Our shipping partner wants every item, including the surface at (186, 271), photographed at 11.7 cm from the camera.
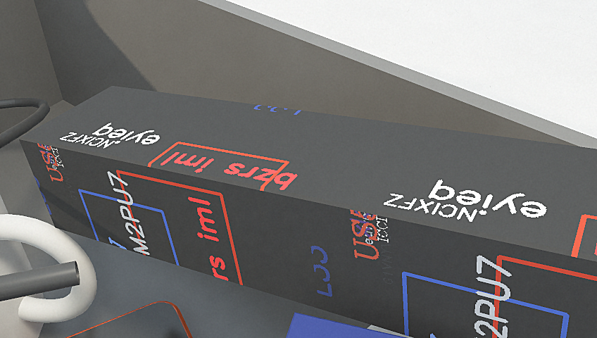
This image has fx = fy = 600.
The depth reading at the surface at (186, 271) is 30.6 cm.
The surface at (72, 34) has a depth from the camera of 36.2 cm.
